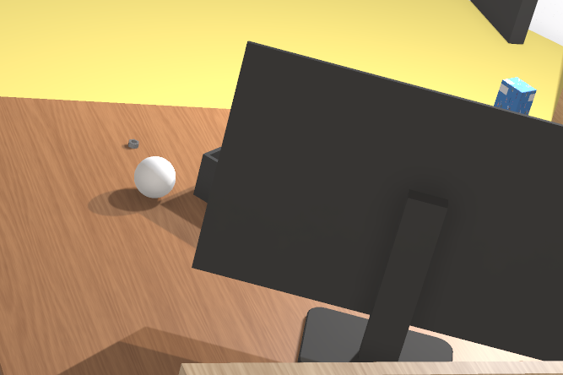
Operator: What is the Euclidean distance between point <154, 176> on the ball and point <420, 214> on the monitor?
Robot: 0.53 m.
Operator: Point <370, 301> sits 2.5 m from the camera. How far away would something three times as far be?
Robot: 7.5 m.
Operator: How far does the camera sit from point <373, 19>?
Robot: 5.34 m.
